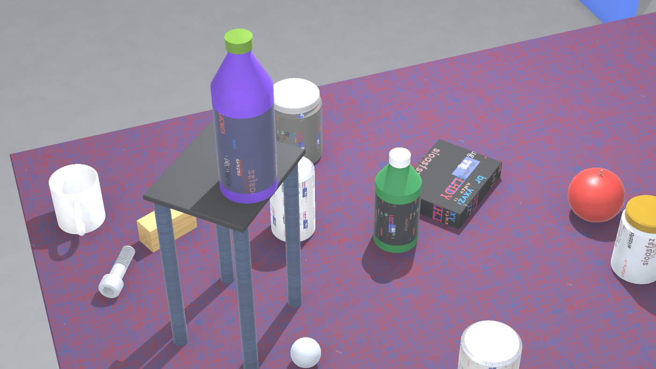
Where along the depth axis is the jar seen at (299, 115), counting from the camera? 1.631 metres
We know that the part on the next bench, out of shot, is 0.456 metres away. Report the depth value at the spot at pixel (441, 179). 1.634 metres
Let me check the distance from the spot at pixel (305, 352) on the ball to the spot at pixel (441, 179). 0.402 metres
